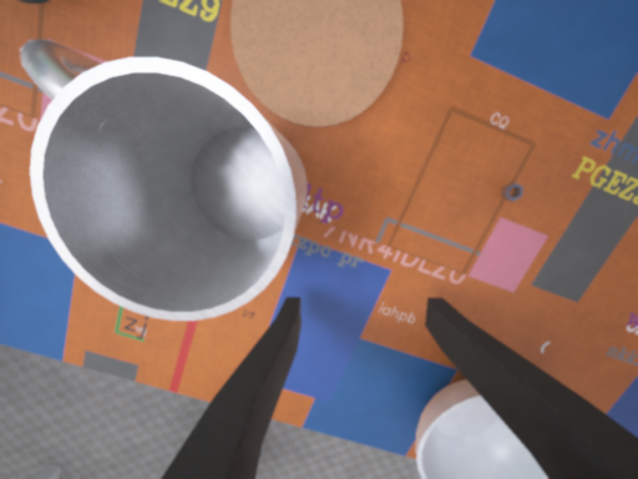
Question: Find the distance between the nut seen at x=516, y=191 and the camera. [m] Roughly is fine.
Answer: 0.16 metres

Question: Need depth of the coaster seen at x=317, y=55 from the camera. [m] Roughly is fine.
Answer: 0.14 metres

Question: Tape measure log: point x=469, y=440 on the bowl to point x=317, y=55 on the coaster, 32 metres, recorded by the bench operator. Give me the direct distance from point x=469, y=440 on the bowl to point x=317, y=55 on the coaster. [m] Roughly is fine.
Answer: 32 metres can't be right. It looks like about 0.29 metres.

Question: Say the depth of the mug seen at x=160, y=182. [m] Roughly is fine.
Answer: 0.12 metres

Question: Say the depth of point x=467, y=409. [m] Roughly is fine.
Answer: 0.2 metres

